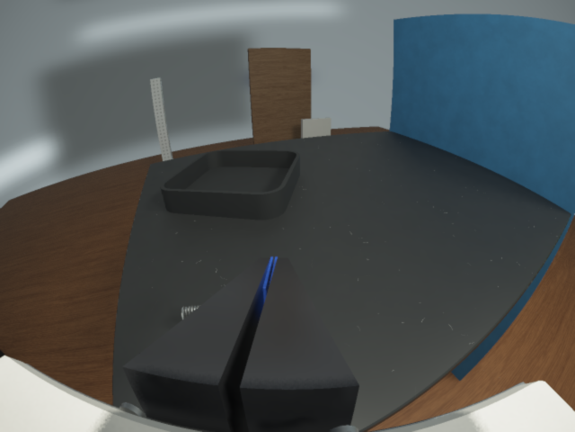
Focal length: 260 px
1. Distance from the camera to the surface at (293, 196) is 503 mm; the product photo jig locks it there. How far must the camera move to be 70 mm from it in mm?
433 mm
